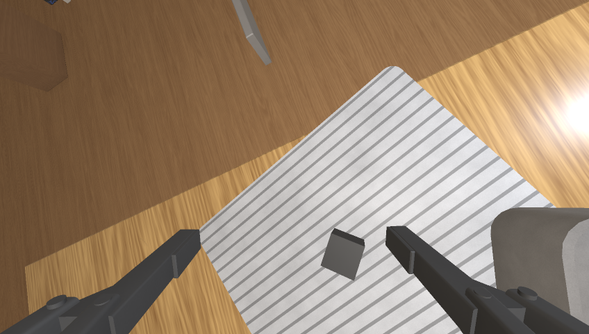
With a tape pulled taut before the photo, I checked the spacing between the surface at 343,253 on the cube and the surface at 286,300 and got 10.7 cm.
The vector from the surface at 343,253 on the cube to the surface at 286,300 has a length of 10.7 cm.
